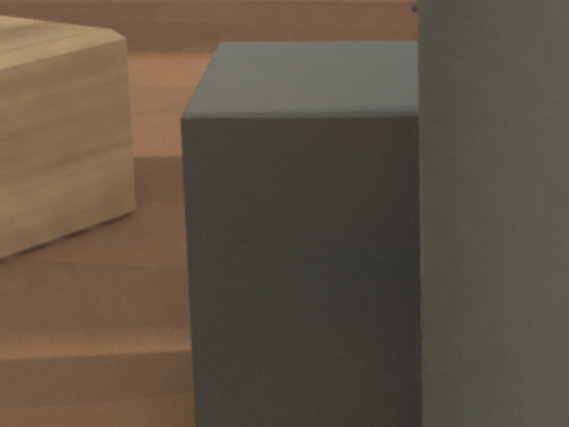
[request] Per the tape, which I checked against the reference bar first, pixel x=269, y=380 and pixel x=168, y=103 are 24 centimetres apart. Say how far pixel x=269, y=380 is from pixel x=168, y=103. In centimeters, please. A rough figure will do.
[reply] 24 centimetres
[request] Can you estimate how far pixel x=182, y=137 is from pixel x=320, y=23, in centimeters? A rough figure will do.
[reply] 35 centimetres
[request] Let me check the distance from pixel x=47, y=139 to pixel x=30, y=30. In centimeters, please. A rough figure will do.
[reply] 3 centimetres
